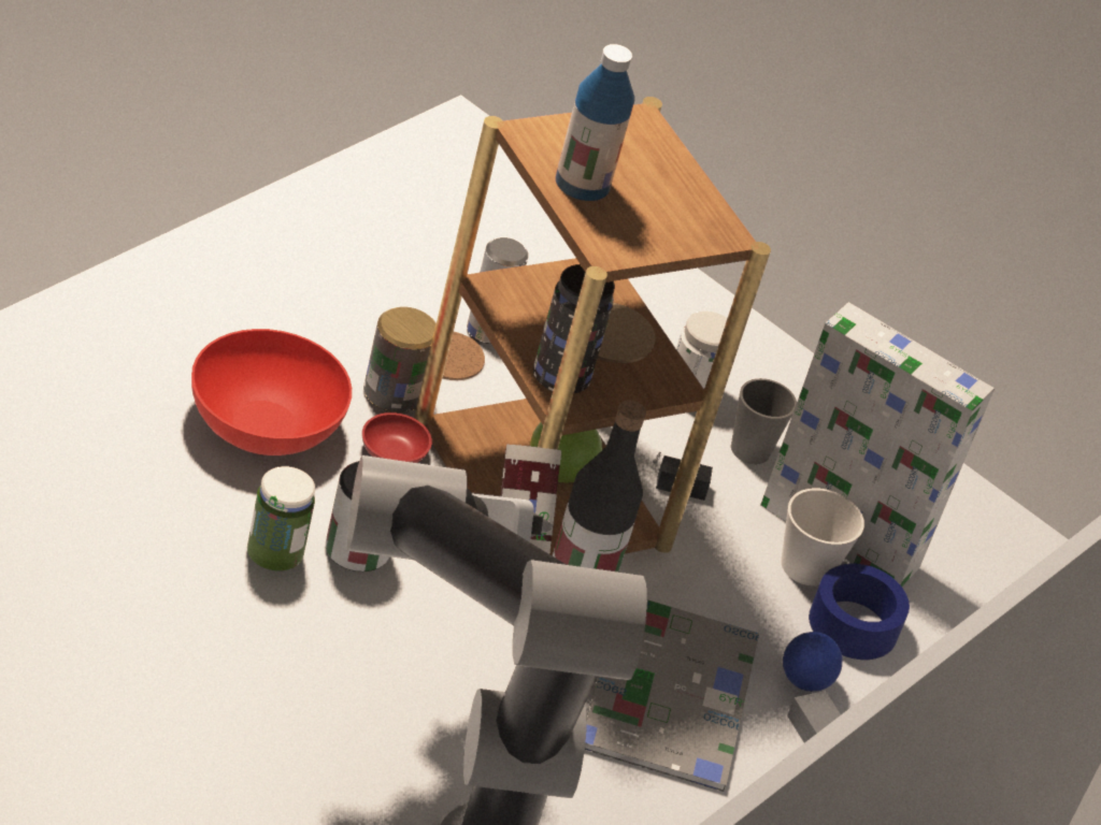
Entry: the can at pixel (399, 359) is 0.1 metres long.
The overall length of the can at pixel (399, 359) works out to 0.1 metres.
